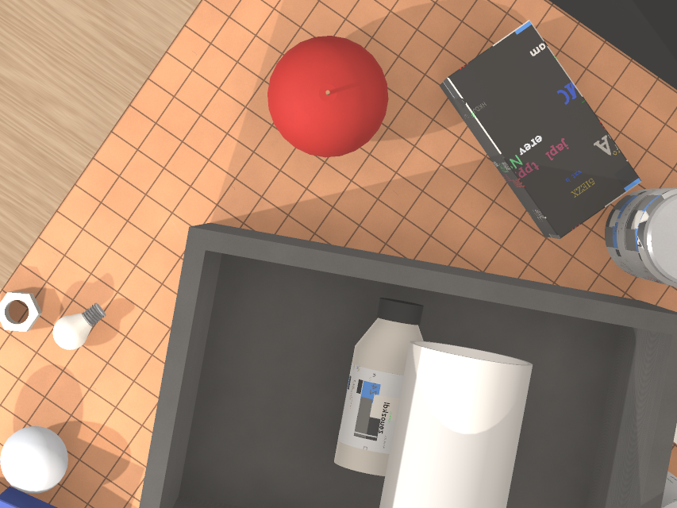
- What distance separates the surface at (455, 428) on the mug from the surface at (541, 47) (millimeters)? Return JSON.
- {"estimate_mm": 248}
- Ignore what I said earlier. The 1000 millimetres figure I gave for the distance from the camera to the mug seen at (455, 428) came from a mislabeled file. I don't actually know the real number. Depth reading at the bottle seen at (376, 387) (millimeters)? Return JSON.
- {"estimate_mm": 1073}
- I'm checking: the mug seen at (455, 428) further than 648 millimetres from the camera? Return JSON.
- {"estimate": true}
